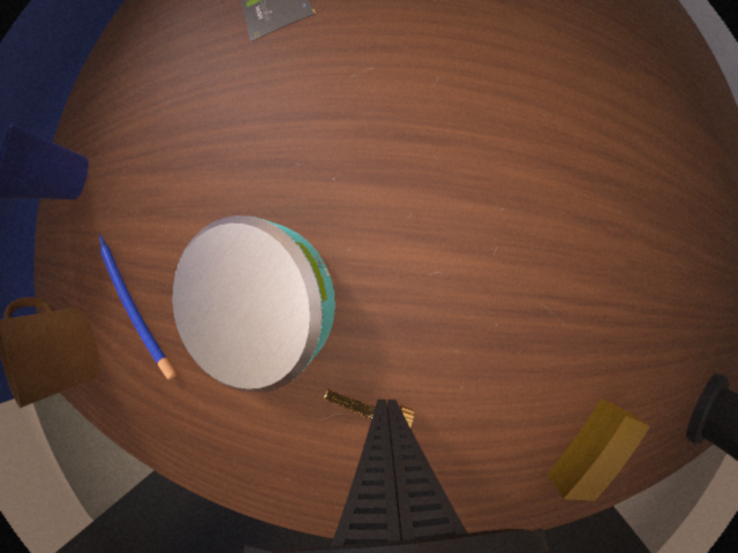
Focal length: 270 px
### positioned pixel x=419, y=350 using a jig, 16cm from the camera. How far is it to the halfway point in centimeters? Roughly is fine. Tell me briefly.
Going by the figure you gave, it's 8cm.

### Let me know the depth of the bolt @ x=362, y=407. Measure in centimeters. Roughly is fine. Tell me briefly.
The camera is 15cm from the bolt @ x=362, y=407.

